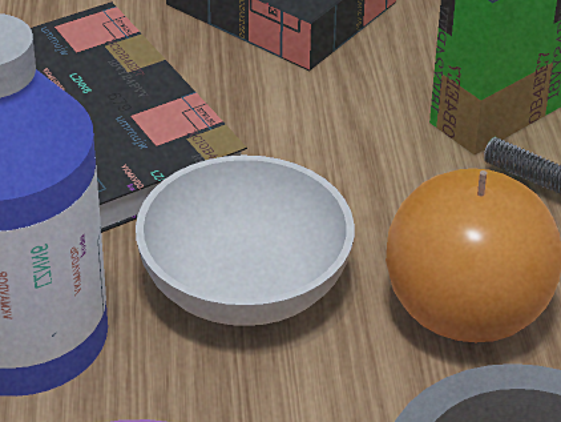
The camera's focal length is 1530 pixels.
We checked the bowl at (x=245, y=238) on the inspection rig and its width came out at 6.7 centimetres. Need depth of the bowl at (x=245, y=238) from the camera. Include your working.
Real span = 6.7 cm (given)
Edges: (137, 240), (352, 240)
Apparent span = 352 - 137 = 215 px
Distance = focal length * real span / apparent span = 1530 * 6.7 / 215 = 47.7 cm
